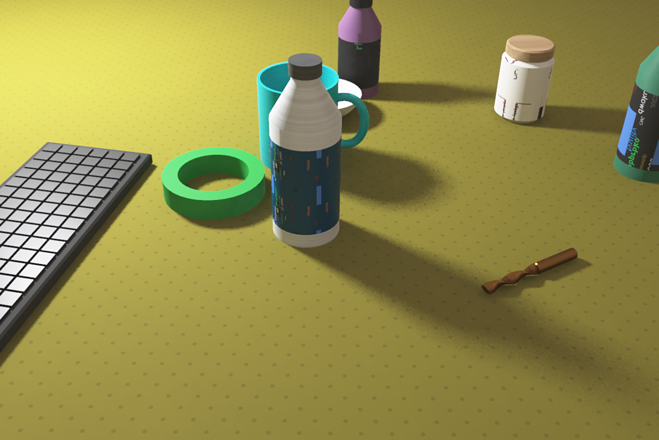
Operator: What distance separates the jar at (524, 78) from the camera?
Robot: 89.8 centimeters
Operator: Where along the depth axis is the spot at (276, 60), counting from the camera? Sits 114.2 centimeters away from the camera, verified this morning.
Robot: 114.2 centimeters
